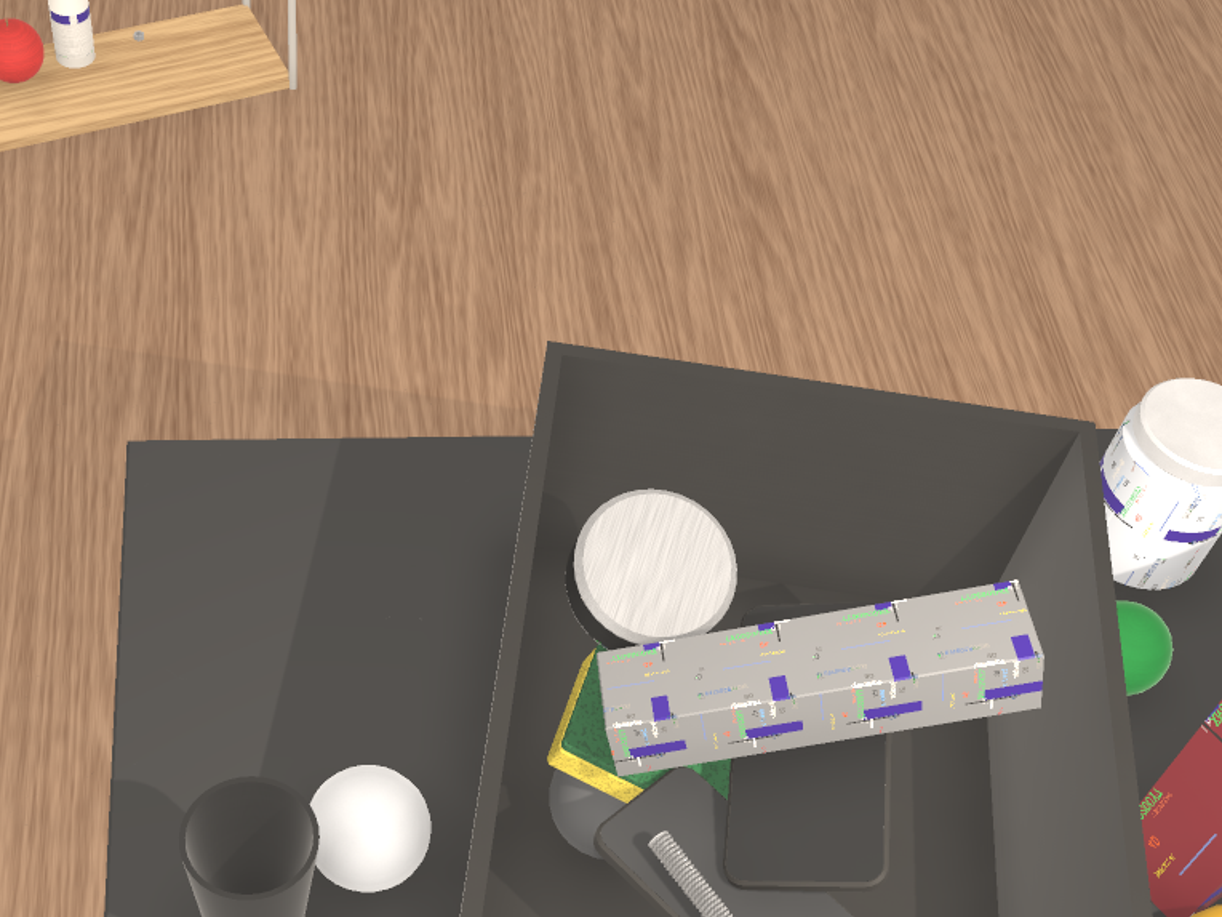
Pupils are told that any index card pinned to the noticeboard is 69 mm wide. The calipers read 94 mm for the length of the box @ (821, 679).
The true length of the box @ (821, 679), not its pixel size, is 94 mm.
